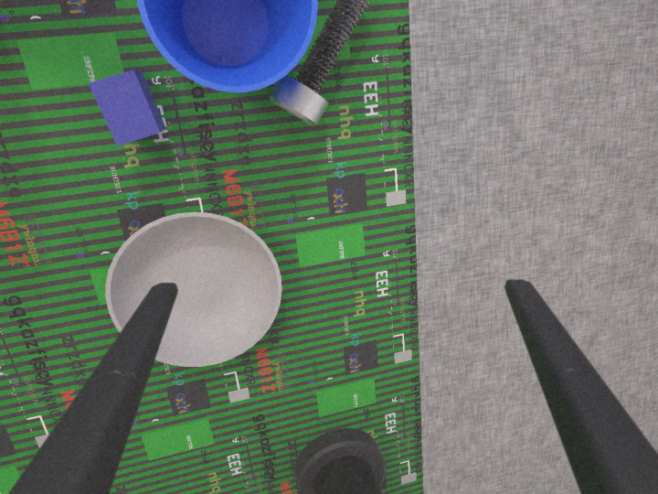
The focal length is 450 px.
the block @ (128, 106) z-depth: 10.6 inches
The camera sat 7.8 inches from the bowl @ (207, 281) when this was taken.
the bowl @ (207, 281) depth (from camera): 7.8 inches
